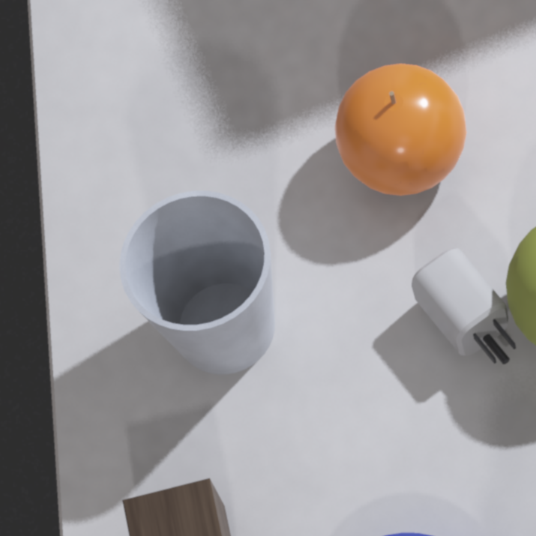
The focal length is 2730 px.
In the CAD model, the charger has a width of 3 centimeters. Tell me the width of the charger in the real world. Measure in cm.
3 centimeters
